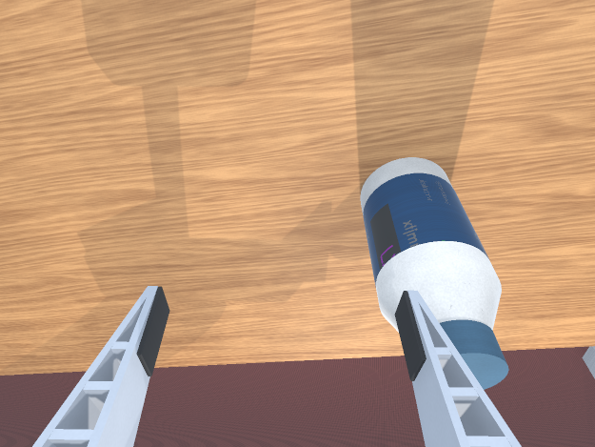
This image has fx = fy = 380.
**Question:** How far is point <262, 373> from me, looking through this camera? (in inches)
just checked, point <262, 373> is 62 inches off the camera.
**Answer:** 62

